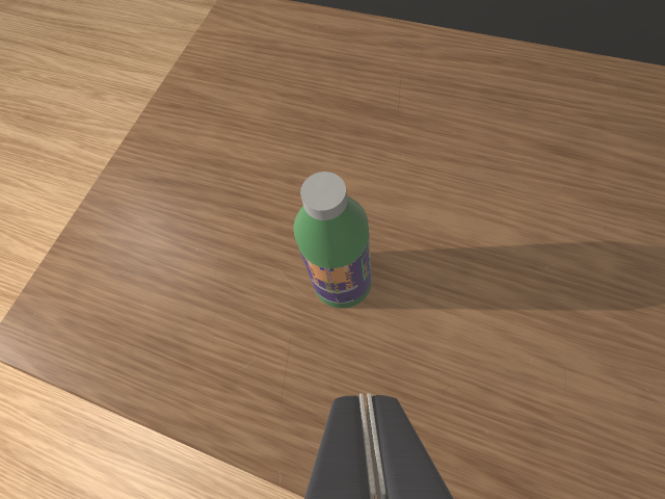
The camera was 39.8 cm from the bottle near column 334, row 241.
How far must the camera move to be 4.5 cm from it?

35.3 cm

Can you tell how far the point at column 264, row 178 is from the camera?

~61.5 cm

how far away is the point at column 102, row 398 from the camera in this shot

~51.2 cm

